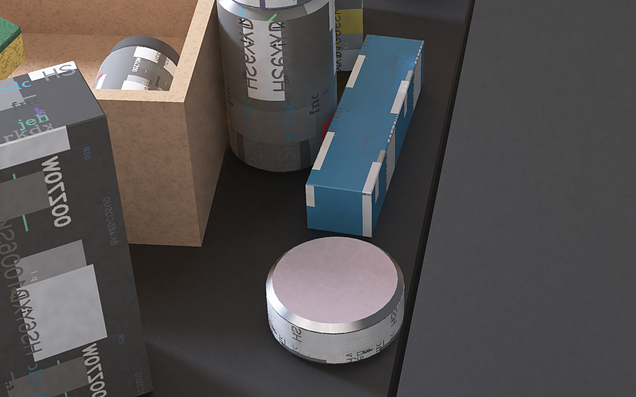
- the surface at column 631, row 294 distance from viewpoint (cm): 180.3
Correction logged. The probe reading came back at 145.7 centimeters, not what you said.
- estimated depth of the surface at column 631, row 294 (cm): 145.7
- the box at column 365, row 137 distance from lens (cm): 71.9
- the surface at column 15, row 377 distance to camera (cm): 57.8
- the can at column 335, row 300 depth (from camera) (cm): 62.6
